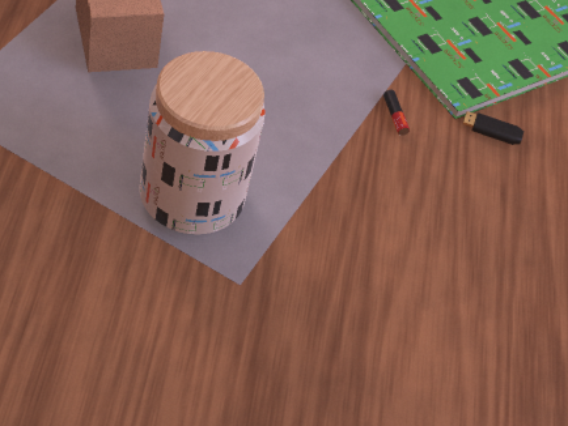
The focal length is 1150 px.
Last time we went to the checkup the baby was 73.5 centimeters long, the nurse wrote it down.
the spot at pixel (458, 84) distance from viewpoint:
100.9 centimeters.
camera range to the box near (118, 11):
91.7 centimeters.
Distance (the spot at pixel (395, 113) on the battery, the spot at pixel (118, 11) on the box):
24.8 centimeters.
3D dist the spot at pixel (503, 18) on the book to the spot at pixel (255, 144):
36 centimeters.
